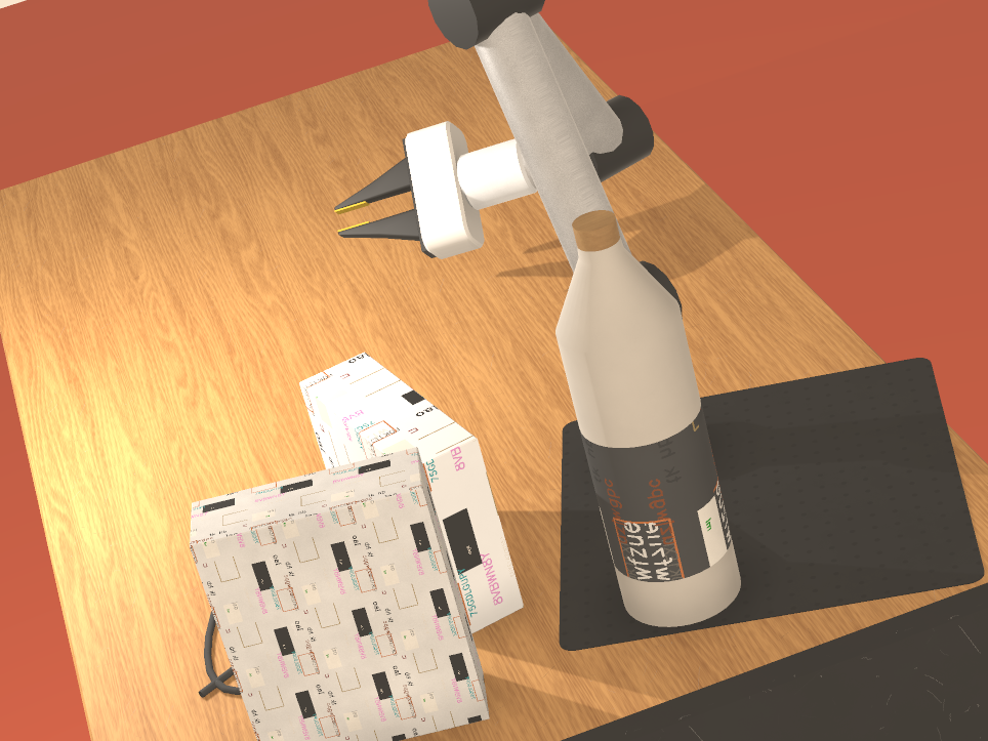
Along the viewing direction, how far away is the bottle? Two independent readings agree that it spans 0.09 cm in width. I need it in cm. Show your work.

0.09 cm can't be right, so I'll go by the picture.
True size ≈ 8.7 cm
Edges: (580, 433), (700, 403)
Size in the image = √((700 - 580)² + (433 - 403)²) = 124 px
Focal length ≈ 2420 px
Distance = focal length · true size / size in the image = 2420 · 8.7 / 124 = 169.8 cm
